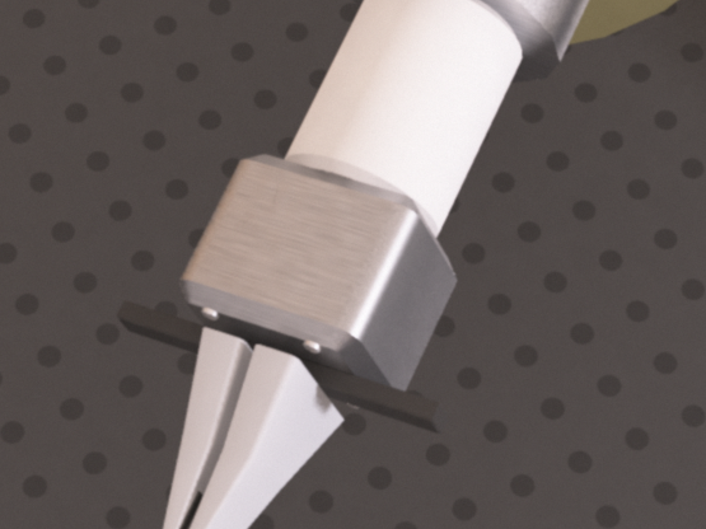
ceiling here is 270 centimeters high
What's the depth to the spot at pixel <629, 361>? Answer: roughly 96.2 centimeters
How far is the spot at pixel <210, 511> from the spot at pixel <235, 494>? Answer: roughly 0.9 centimeters
